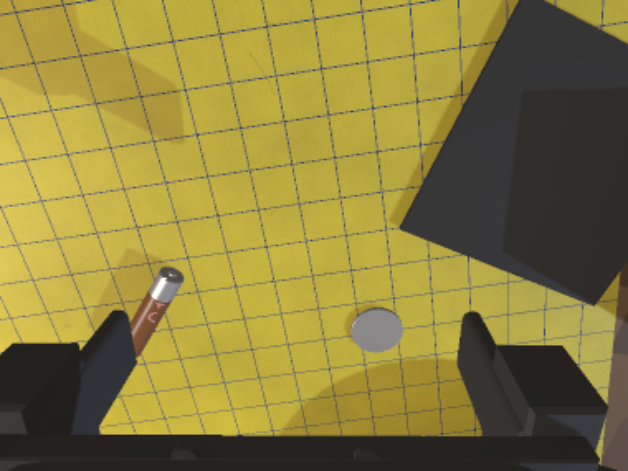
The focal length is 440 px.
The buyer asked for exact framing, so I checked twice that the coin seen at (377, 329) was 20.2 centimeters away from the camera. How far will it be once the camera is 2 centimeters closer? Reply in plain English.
That would be 18.2 centimeters.
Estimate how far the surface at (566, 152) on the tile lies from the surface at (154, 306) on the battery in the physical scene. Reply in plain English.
I get 17.5 centimeters.
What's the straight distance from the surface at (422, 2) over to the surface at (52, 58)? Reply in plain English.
Straight line: 13.2 centimeters.
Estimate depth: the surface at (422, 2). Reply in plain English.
14.7 centimeters from the camera.
